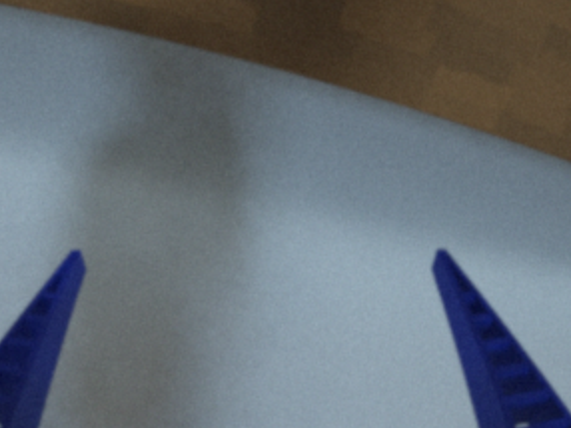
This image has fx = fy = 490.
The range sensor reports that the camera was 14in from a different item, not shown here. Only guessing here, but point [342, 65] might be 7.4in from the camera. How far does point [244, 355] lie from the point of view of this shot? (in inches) Around 10in.
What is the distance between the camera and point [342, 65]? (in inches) Depth: 8.8in.
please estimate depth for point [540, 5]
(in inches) 8.1in from the camera.
